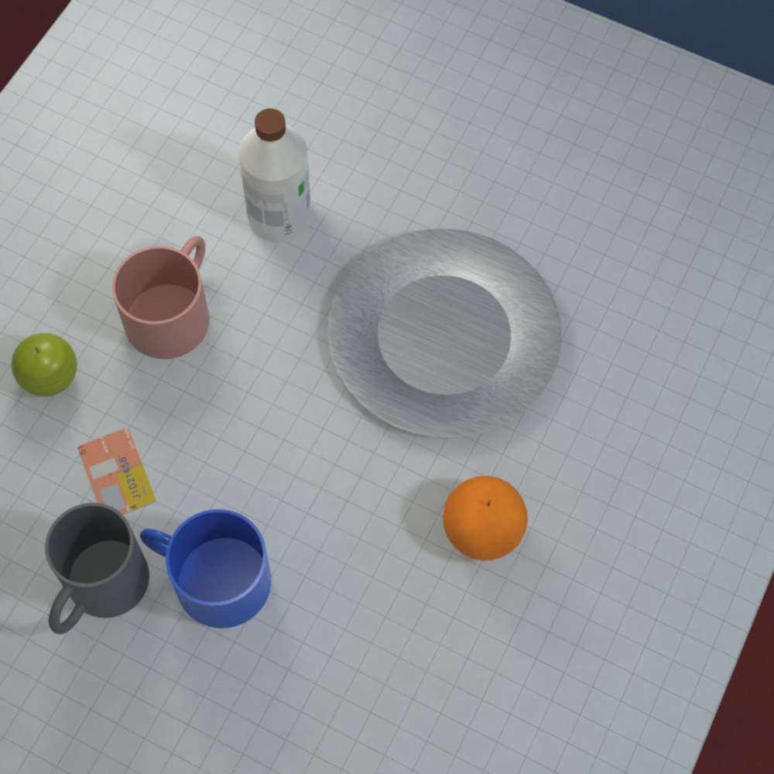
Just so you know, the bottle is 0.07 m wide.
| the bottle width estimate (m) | 0.07 |
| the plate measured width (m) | 0.25 |
